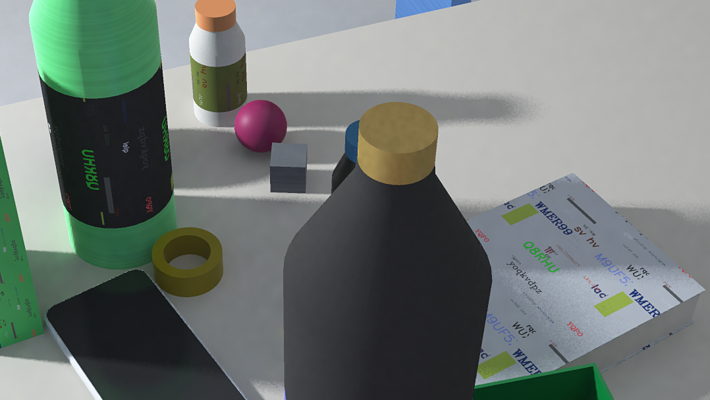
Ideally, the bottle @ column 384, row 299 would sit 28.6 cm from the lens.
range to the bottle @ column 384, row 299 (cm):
46.2
